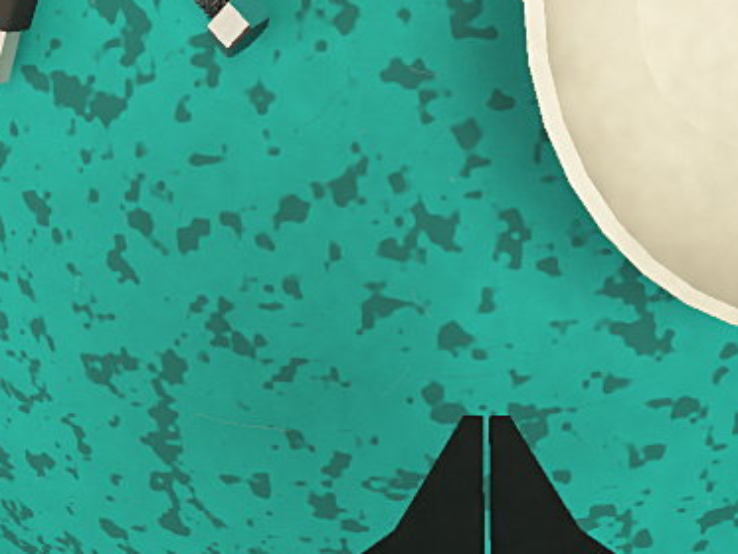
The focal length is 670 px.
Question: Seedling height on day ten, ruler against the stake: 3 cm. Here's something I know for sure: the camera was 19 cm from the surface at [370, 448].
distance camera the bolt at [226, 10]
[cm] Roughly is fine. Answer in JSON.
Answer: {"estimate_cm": 14}

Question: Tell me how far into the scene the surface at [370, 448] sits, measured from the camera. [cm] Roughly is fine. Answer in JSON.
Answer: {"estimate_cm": 19}

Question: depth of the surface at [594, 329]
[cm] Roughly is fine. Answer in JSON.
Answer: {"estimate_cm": 16}

